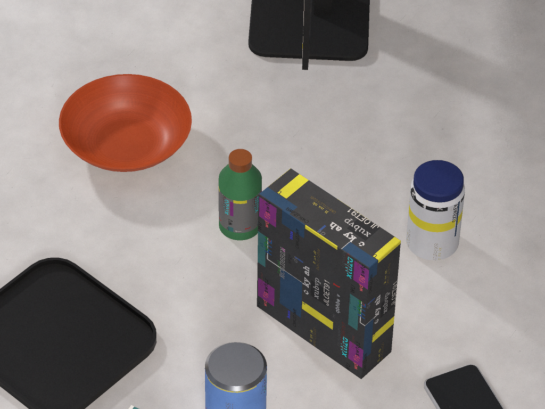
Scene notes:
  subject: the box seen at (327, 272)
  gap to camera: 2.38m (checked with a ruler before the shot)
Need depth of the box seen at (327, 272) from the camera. 2.38m.
